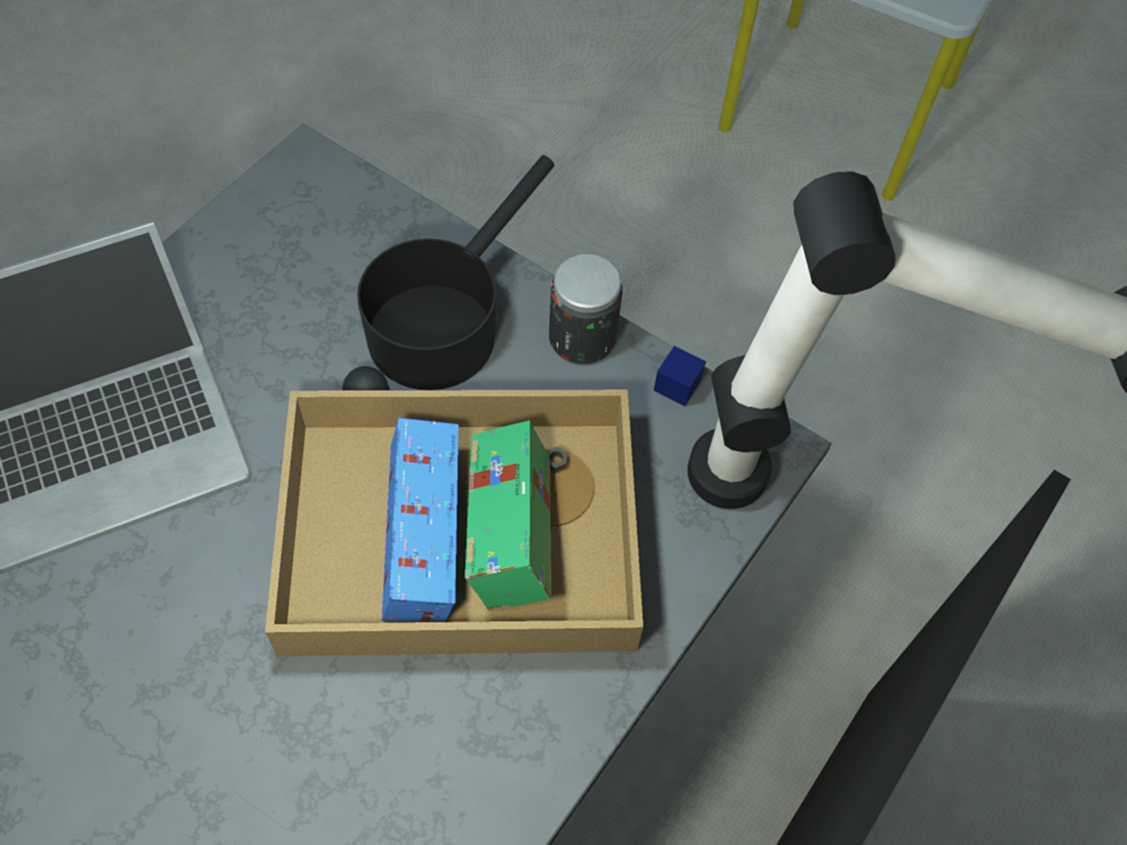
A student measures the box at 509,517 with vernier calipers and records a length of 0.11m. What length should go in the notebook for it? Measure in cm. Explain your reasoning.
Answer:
Physical span ≈ 11.0 cm (from the question)
There's nothing to calculate: the length is 11.0 cm.
